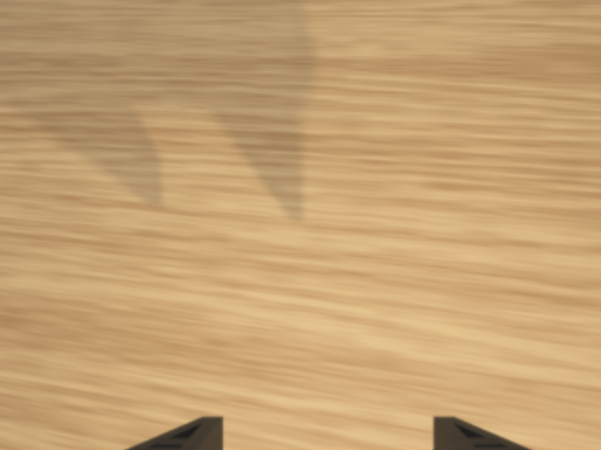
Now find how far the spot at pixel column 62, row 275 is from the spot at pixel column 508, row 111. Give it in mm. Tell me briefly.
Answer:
roughly 250 mm
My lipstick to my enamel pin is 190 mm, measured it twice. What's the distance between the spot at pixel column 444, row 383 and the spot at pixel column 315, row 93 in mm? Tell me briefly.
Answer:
I get 182 mm.
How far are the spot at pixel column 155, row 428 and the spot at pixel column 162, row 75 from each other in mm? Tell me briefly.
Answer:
Straight line: 220 mm.
